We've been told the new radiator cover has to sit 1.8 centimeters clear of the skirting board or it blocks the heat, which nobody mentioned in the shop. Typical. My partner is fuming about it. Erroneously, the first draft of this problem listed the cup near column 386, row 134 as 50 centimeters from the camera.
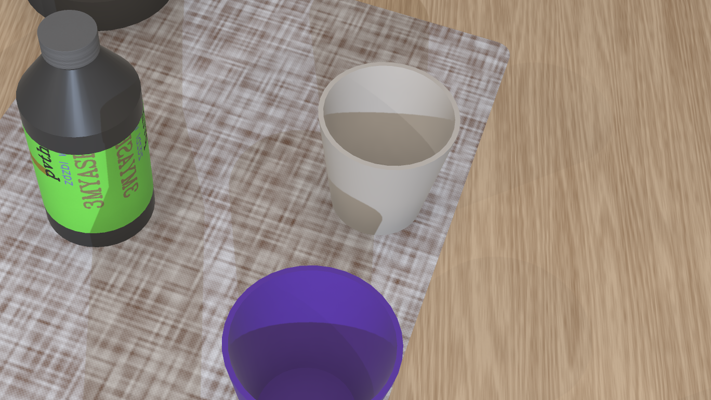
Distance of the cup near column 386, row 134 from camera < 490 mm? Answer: No
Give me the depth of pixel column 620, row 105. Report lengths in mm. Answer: 745 mm
